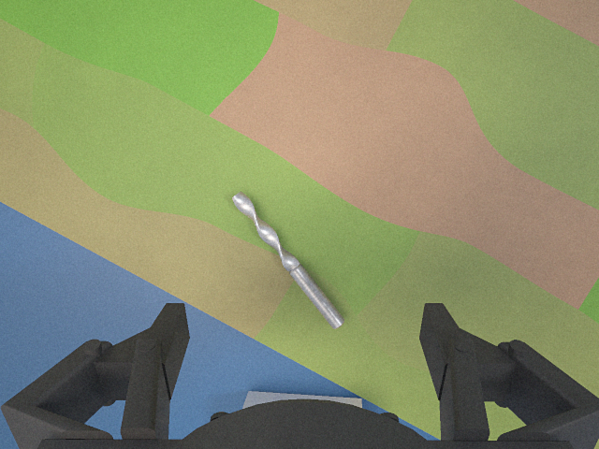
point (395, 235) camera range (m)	0.21
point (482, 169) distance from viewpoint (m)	0.201
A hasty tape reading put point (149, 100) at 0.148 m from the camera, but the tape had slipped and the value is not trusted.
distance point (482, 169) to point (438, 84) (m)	0.04
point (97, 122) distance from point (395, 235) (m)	0.142
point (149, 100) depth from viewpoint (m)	0.207
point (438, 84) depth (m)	0.195
